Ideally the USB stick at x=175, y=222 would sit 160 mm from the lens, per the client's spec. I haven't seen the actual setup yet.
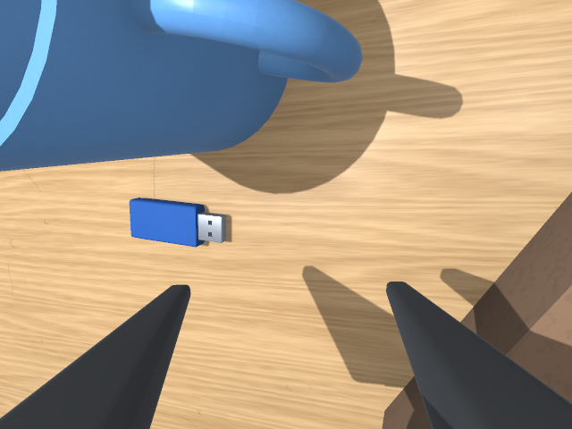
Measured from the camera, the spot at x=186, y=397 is 204 mm away.
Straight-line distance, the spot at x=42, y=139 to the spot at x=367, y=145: 108 mm.
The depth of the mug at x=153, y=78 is 84 mm.
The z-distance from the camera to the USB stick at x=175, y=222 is 174 mm.
